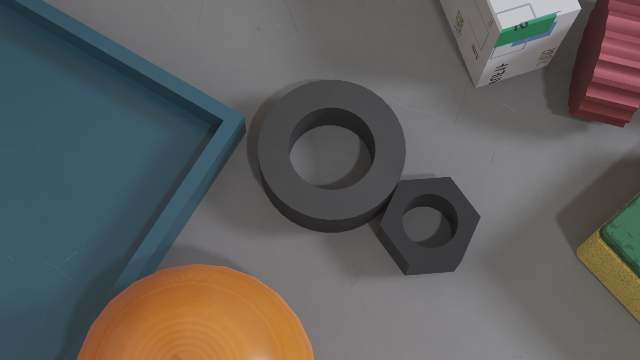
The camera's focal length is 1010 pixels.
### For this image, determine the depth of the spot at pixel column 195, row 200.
about 0.375 metres

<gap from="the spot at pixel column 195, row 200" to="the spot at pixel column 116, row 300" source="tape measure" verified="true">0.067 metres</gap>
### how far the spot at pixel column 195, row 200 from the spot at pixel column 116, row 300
0.067 metres

